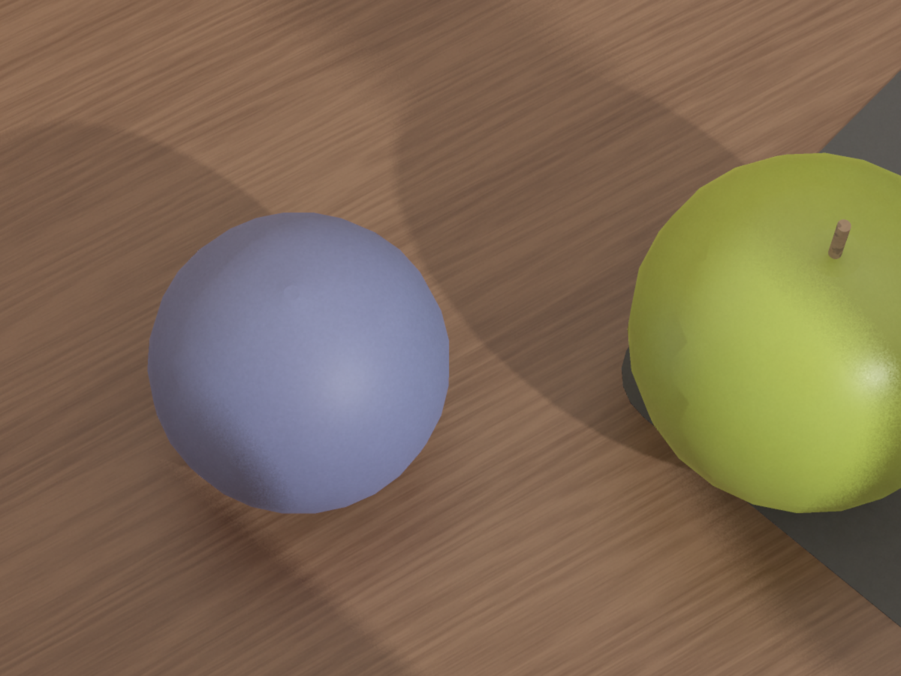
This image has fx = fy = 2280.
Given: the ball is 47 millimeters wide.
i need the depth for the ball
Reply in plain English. The camera is 342 millimeters from the ball.
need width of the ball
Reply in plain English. The stated value is 47 millimeters.
